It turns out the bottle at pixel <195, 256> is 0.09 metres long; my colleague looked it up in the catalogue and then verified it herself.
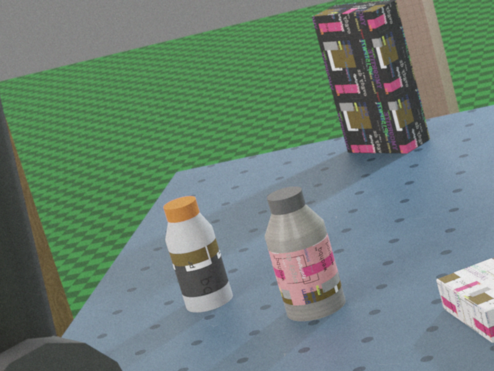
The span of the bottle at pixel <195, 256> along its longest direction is 0.09 metres.
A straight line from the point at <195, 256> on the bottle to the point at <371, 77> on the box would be 0.33 metres long.
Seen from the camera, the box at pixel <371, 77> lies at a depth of 1.38 metres.
